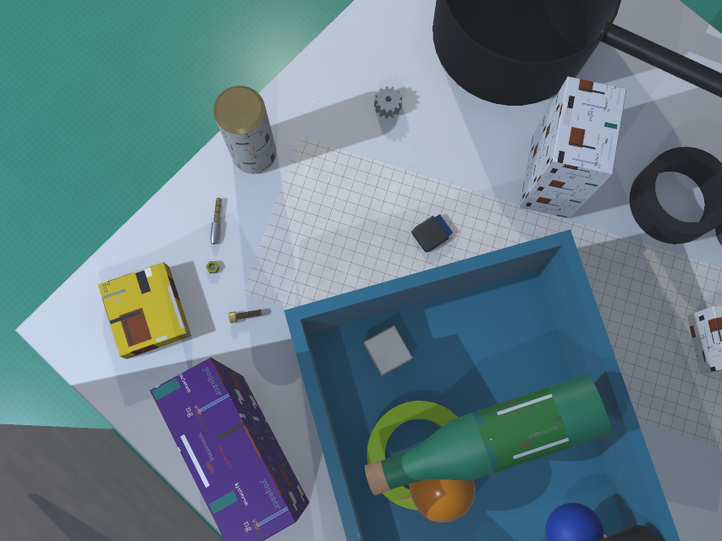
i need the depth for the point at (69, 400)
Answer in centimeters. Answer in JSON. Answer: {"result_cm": 163.1}
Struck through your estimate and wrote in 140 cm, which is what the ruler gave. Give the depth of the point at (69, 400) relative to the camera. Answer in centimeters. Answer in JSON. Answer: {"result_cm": 140}
